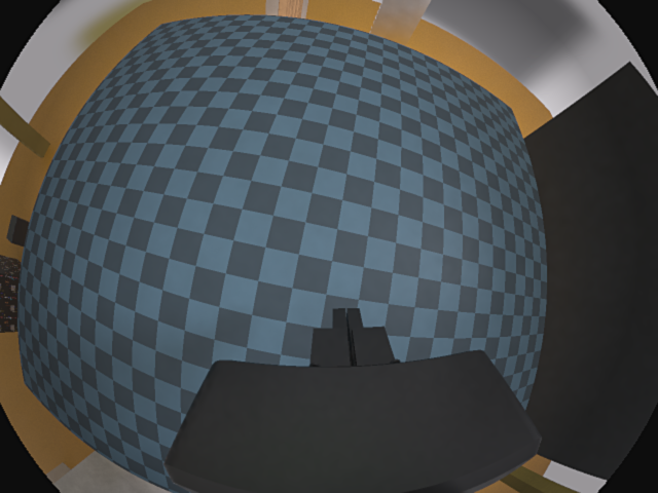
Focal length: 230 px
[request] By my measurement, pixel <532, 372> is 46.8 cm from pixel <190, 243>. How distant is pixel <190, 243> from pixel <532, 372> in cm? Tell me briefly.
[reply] 46.8 cm
